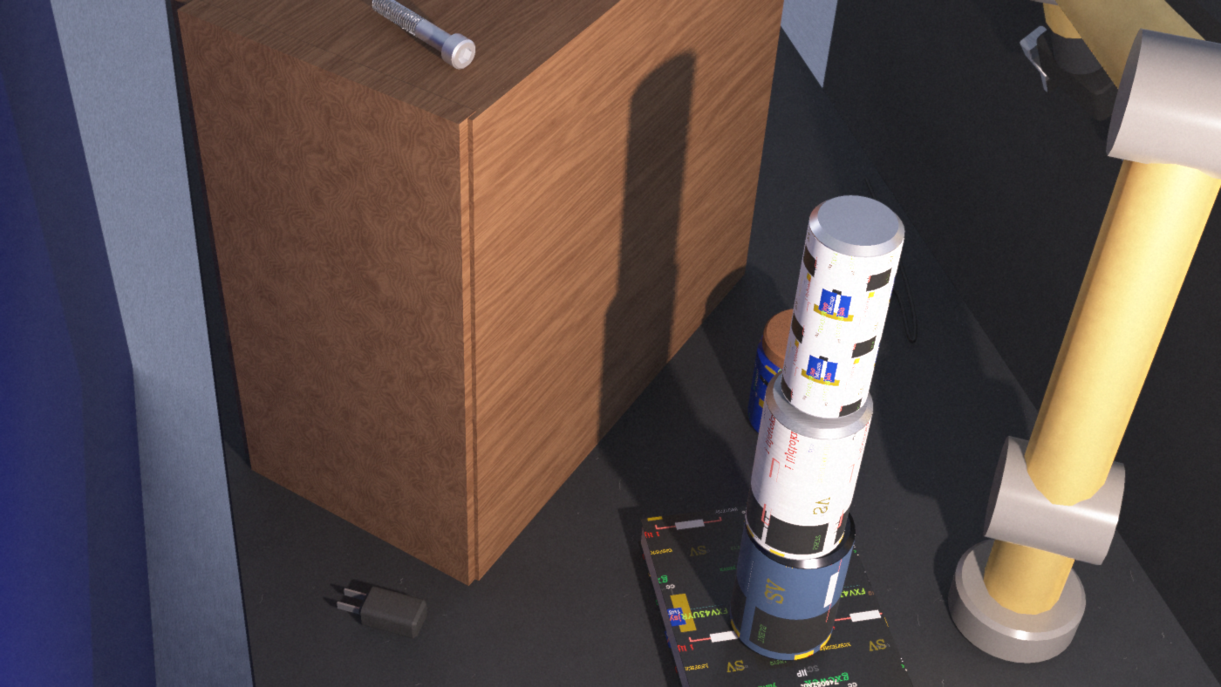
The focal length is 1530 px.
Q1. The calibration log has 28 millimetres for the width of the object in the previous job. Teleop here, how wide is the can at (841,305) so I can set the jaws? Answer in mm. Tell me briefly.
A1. For the can at (841,305), the width is 52 millimetres.

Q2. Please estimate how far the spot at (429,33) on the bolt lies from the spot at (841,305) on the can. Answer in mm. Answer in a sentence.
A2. Measured point to point, the spot at (429,33) on the bolt and the spot at (841,305) on the can are 289 millimetres apart.

